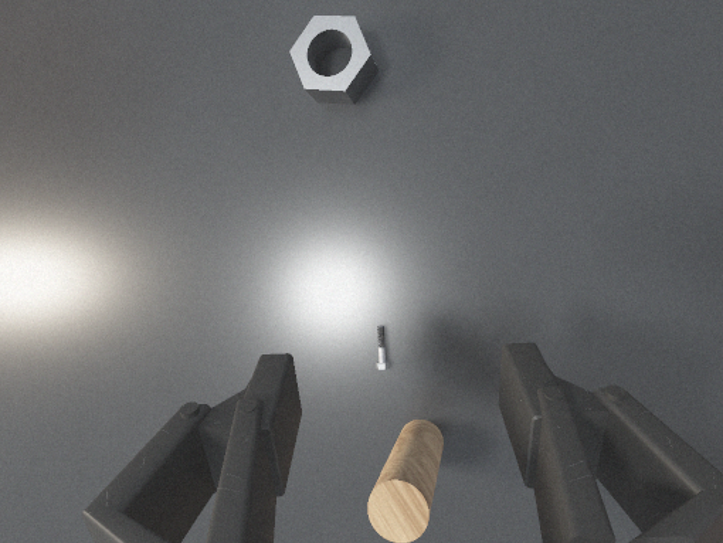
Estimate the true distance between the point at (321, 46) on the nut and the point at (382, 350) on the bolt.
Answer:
6.6 inches
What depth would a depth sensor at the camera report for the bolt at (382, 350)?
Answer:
9.8 inches
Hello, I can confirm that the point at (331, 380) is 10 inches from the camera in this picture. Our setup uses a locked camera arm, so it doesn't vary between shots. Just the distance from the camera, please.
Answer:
10 inches
